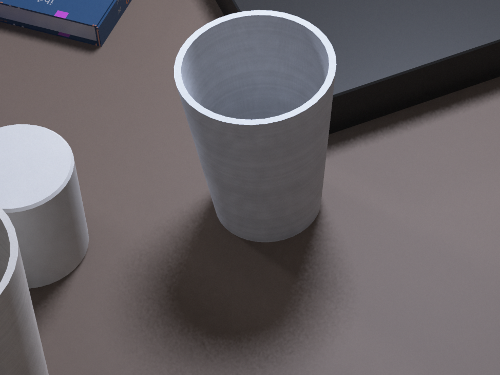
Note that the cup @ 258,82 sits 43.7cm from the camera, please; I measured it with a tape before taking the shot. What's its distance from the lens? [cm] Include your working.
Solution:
Distance = 43.7 cm (from the question)
No estimate is needed, so the answer is 43.7 cm.
